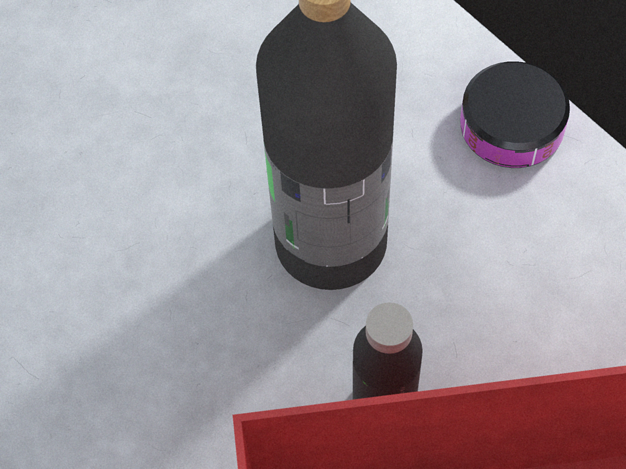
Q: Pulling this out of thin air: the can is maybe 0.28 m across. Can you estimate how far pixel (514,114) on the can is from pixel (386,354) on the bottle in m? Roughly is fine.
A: approximately 0.28 m
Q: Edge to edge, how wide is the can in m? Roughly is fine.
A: approximately 0.08 m
